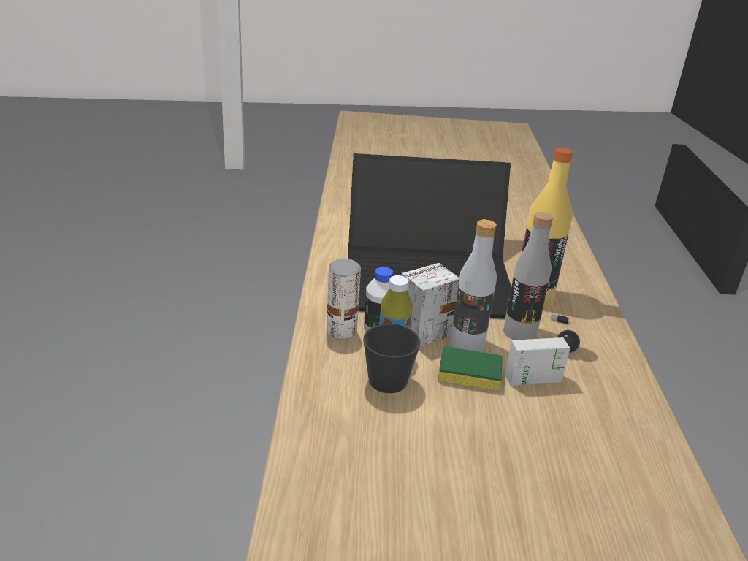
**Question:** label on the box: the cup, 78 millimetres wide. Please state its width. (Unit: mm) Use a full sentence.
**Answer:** The width across the cup works out to 78 millimetres.

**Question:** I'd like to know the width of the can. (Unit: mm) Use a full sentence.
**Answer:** In reality, the can is 51 millimetres wide.

